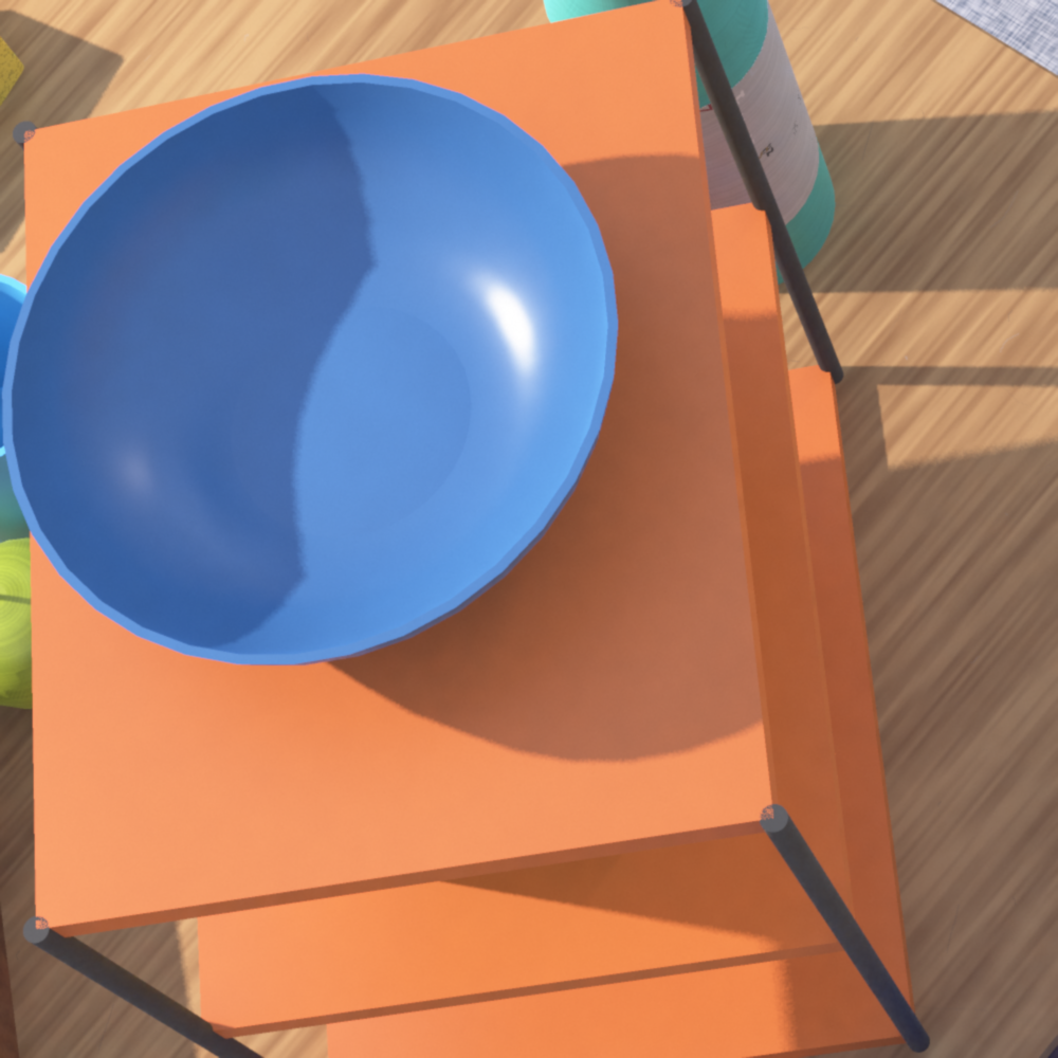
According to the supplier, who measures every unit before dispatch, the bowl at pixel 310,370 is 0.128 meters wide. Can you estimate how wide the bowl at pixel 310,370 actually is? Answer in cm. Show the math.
True size = 12.8 cm (given)
Answer: 12.8 cm
